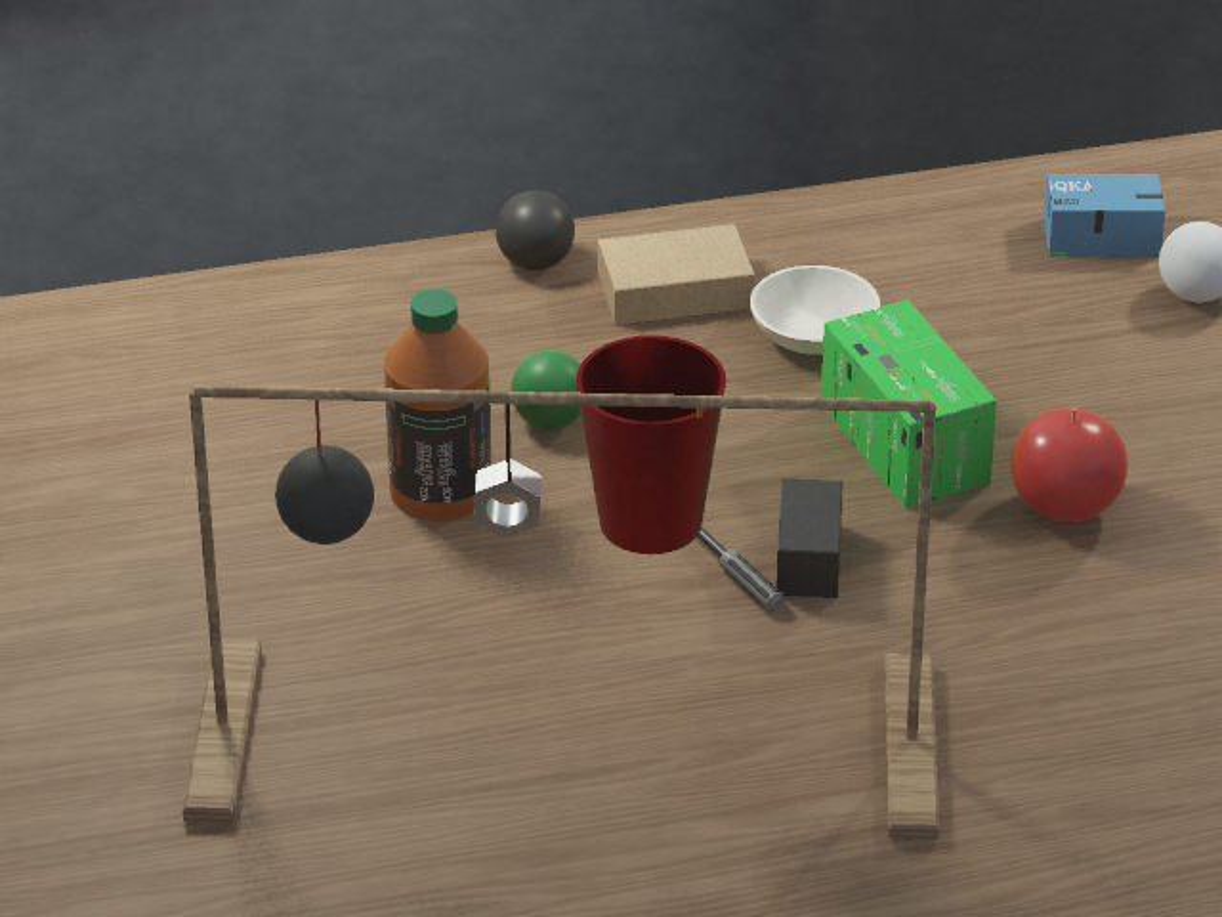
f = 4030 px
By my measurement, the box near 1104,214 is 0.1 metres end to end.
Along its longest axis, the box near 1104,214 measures 0.1 metres.
